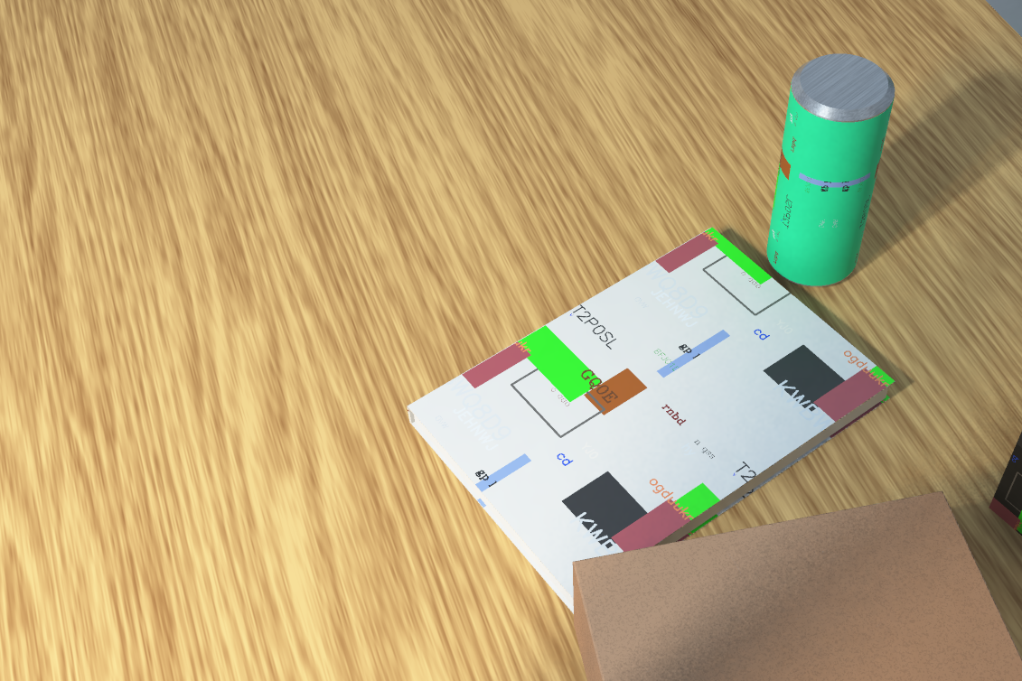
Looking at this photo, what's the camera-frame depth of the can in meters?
about 0.702 m
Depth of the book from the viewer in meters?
about 0.71 m
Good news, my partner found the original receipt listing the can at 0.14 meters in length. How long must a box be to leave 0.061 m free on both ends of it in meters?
0.262 m
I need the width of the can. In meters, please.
about 0.053 m
